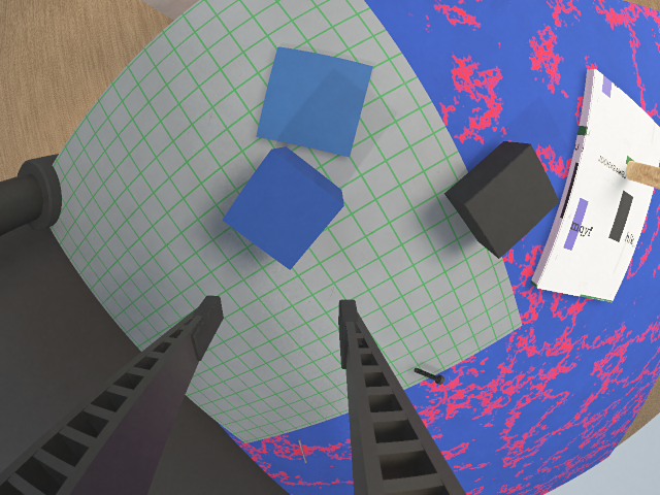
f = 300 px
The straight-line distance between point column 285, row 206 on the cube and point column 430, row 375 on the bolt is 0.261 m.
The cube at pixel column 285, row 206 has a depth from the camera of 0.194 m.
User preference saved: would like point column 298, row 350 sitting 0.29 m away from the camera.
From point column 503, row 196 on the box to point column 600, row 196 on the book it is 0.164 m.
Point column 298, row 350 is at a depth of 0.311 m.
